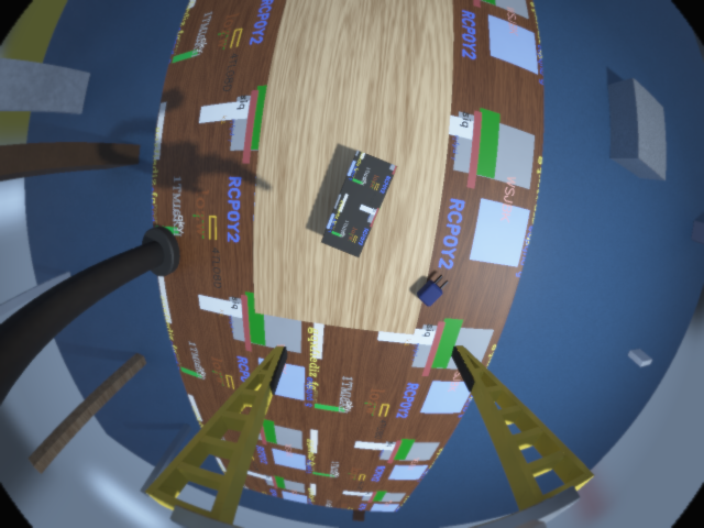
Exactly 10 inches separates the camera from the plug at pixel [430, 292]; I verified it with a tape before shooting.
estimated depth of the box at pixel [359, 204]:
9 inches
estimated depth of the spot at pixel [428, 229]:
10 inches
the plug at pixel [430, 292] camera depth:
10 inches
